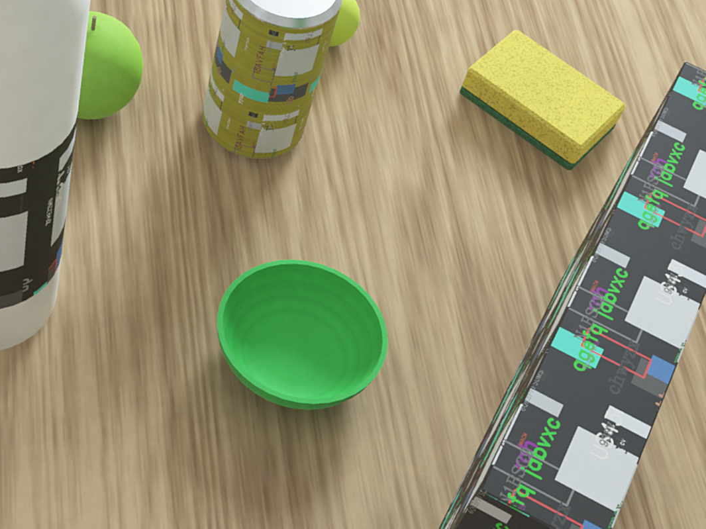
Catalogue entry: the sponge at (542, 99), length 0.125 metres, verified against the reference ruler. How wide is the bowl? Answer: 0.124 metres
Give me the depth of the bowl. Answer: 1.092 metres
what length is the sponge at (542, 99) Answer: 0.125 metres
